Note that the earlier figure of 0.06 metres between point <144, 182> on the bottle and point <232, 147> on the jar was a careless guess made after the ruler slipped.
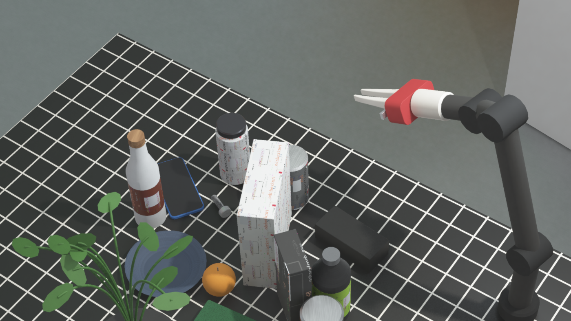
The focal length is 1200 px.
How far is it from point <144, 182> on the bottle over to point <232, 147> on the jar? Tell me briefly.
Looks like 0.18 metres.
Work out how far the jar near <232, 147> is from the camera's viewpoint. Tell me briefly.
Estimated at 2.23 metres.
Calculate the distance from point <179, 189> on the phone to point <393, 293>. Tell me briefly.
Roughly 0.47 metres.
